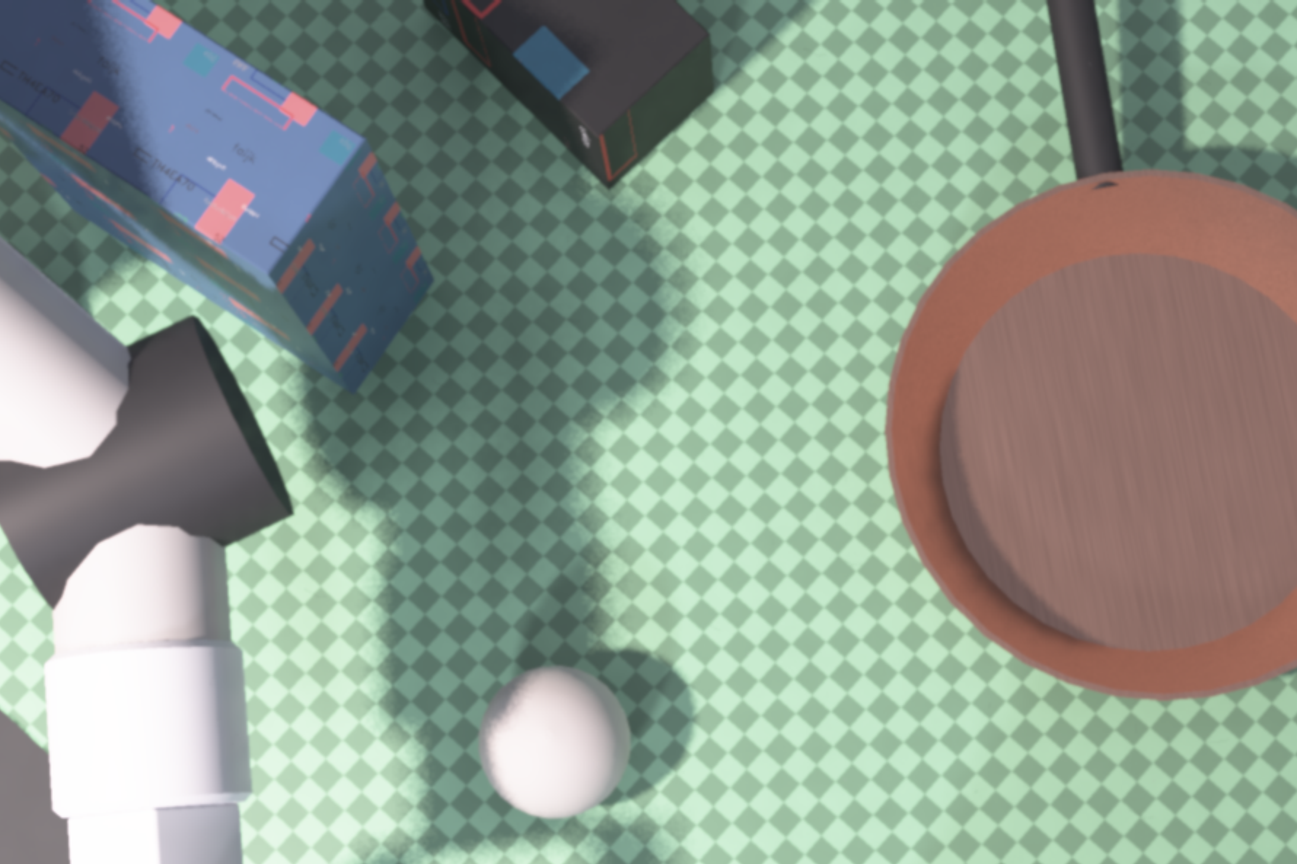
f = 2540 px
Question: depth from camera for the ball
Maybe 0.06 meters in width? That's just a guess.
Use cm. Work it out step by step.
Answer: Physical span ≈ 6.5 cm
Edges: (501, 795), (608, 688)
Span in pixels = sqrt((608 - 501)^2 + (795 - 688)^2) = 151 px
Depth = focal length * physical span / span in pixels = 2540 * 6.5 / 151 = 109.3 cm
